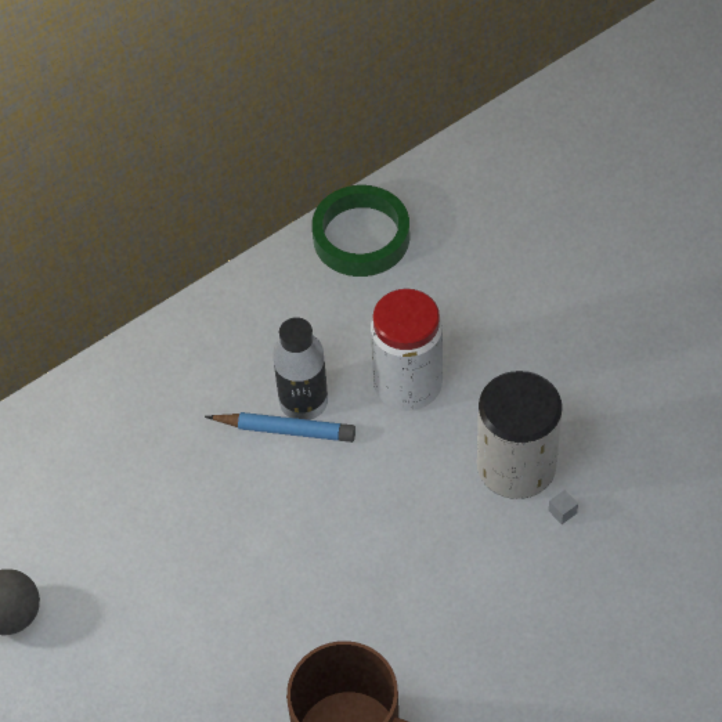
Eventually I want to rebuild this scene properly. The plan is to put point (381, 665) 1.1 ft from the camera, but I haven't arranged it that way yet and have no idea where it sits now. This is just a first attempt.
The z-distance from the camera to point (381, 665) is 5 ft.
